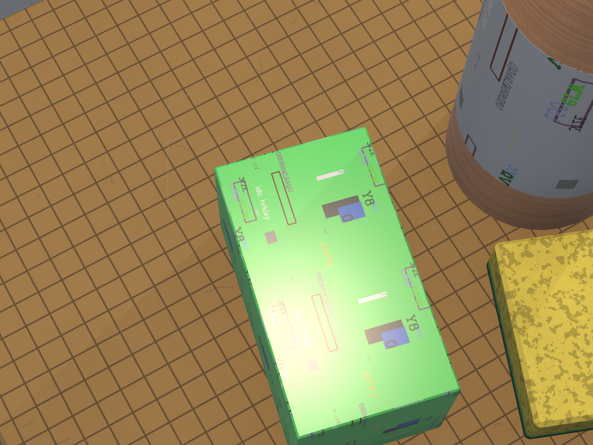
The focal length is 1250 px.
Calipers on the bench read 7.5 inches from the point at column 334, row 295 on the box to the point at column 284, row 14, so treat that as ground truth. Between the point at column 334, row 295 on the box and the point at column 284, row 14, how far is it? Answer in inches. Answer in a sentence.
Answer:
The direct distance between the point at column 334, row 295 on the box and the point at column 284, row 14 works out to 7.5 inches.
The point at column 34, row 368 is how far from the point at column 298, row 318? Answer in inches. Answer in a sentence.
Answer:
The segment joining the point at column 298, row 318 and the point at column 34, row 368 has a length of 5.5 inches.
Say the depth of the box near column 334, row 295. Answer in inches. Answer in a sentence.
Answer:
Along the camera's viewing axis, the box near column 334, row 295 is 20.2 inches out.
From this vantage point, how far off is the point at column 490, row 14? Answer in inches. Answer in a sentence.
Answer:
Seen from the camera, the point at column 490, row 14 lies at a depth of 19.2 inches.
